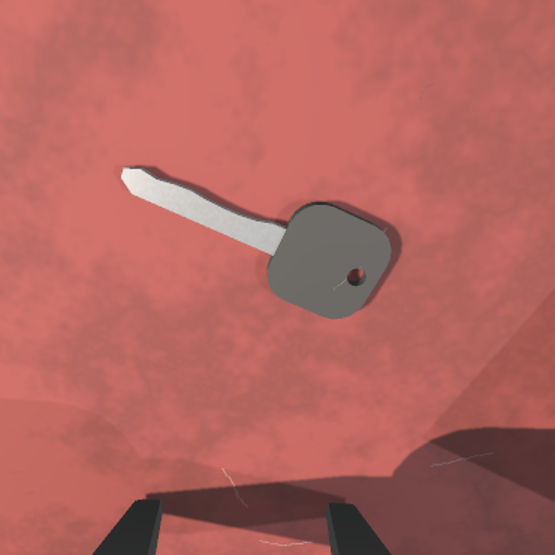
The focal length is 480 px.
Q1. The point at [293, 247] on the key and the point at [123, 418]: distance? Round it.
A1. about 6 centimetres

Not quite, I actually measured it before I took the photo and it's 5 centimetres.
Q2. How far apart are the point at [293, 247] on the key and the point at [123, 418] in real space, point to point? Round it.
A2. 5 centimetres

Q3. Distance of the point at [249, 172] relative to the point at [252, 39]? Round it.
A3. about 2 centimetres

